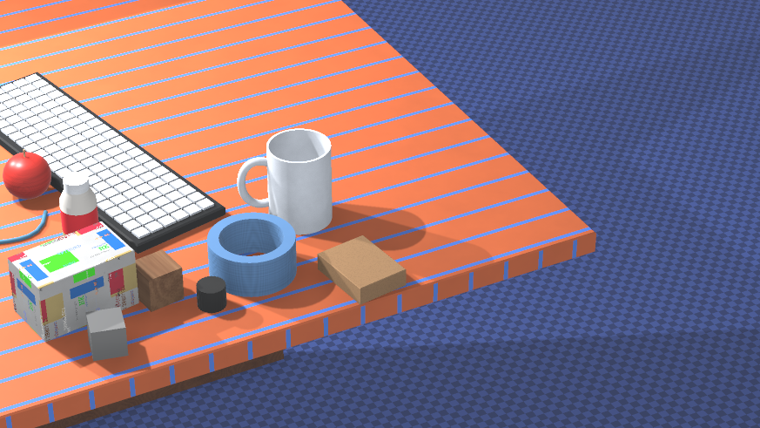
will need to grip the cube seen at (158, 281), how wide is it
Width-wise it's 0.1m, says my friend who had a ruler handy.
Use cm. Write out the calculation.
Real span ≈ 10.0 cm (your figure)
No estimate is needed, so the answer is 10.0 cm.
